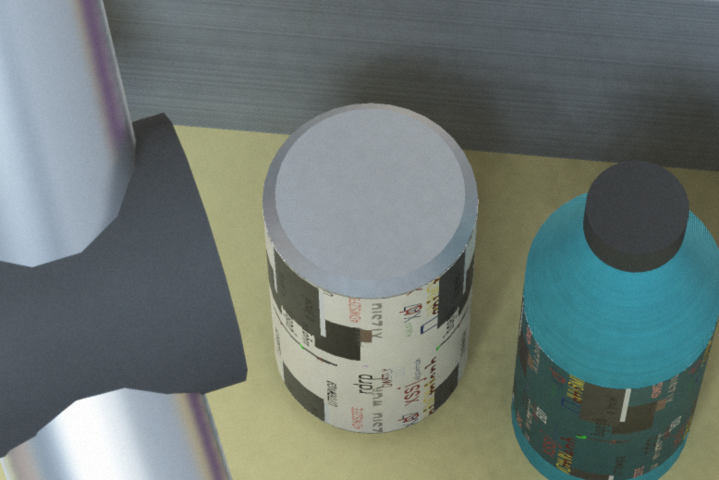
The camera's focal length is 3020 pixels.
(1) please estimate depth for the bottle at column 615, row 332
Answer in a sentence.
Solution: The bottle at column 615, row 332 sits about 89.9 cm away.
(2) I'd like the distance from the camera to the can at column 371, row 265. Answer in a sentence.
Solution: I'd say 91.2 cm.
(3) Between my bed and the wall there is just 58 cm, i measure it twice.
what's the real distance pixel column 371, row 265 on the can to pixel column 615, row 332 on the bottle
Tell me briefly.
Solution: Around 7.6 cm.
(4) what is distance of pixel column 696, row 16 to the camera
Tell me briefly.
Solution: 96.1 cm, roughly.
